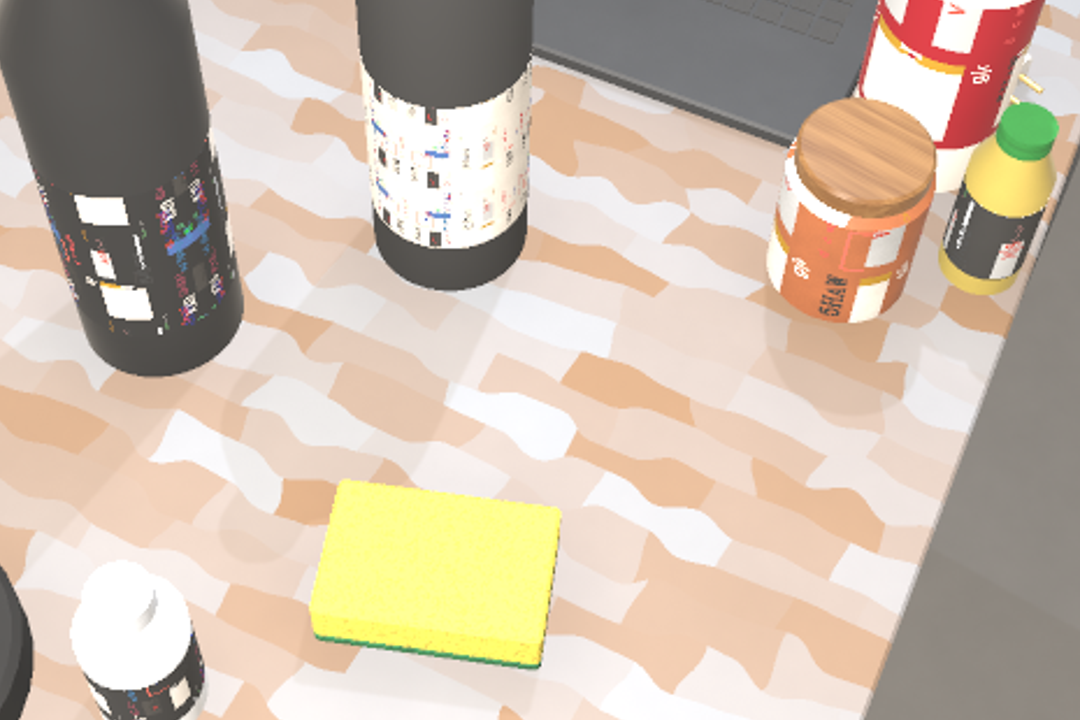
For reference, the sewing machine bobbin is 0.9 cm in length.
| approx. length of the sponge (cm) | 11.2 |
